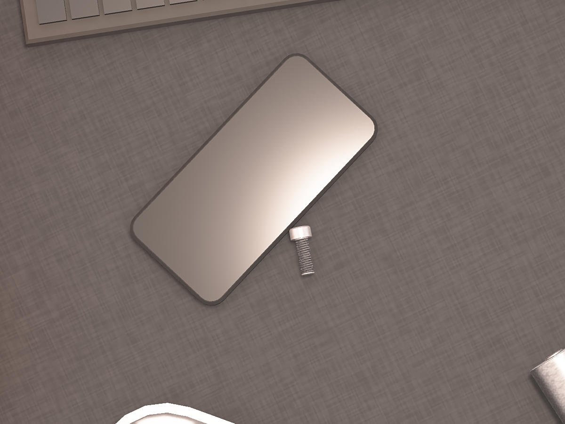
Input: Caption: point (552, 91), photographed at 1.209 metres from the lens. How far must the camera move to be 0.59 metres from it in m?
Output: 0.619 metres.
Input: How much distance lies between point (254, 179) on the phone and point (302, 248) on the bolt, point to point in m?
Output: Roughly 0.049 metres.
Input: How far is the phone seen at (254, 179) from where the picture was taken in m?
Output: Roughly 1.195 metres.
